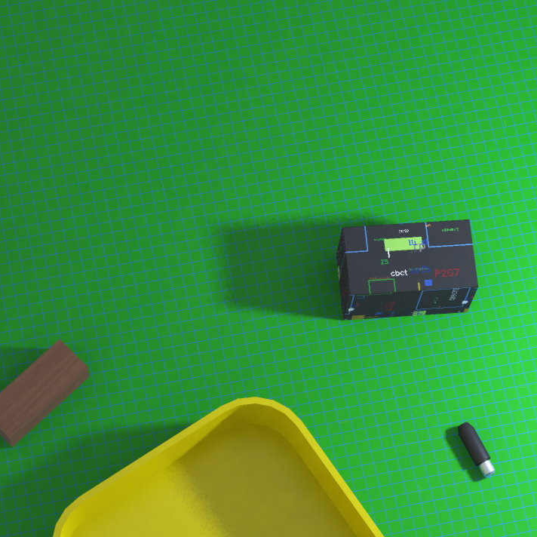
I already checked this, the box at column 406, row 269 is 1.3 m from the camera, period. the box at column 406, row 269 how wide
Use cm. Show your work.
Depth ≈ 130.0 cm, as given
Endpoints: (338, 274), (475, 265)
Apparent size = sqrt((475 - 338)^2 + (274 - 265)^2) = 137 px
Focal length ≈ 1830 px
Physical size = depth * apparent size / focal length = 130.0 * 137 / 1830 = 9.7 cm
